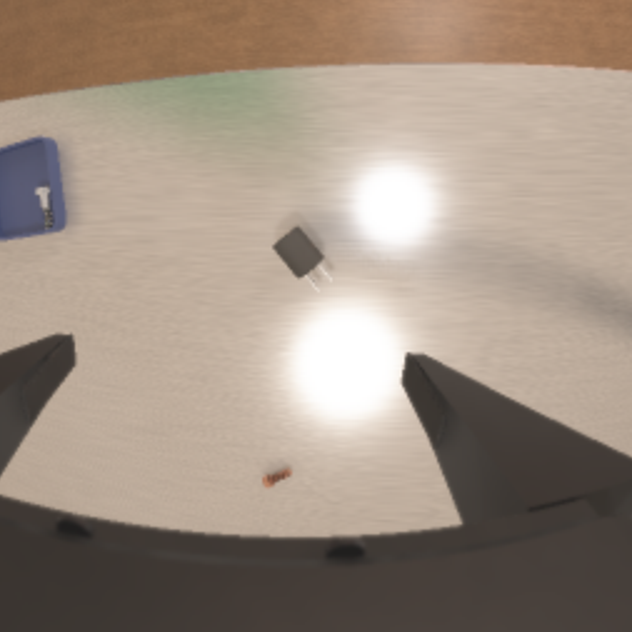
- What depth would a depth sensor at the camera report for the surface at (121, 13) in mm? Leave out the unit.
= 940
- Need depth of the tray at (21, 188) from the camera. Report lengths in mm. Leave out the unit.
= 370
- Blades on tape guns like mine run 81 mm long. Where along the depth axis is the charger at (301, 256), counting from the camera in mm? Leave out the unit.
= 339
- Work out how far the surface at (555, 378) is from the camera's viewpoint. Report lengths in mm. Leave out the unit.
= 373
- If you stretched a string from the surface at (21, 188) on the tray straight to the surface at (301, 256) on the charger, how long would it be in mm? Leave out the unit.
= 279
